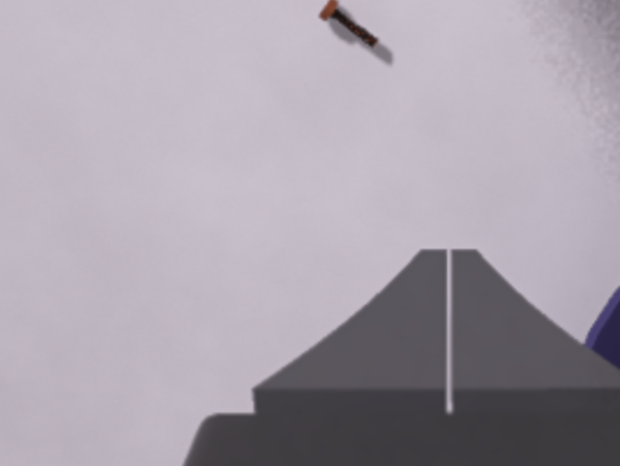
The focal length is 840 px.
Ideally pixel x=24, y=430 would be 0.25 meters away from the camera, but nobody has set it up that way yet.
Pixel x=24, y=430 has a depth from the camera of 0.35 meters.
